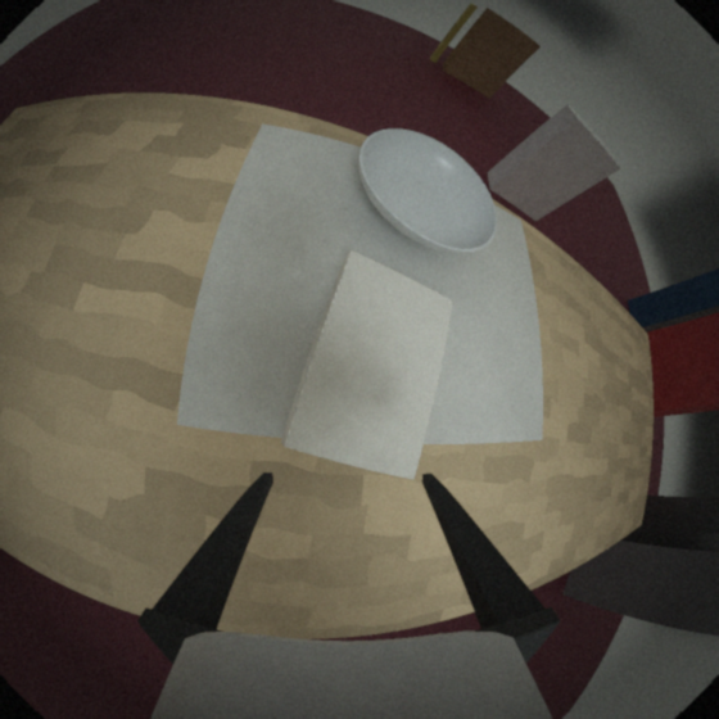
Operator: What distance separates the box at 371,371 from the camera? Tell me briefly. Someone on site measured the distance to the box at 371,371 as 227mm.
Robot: It's 227mm away.
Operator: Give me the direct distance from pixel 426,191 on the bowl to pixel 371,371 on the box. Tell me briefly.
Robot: 246mm
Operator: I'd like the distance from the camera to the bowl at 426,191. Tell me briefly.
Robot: The depth is 320mm.
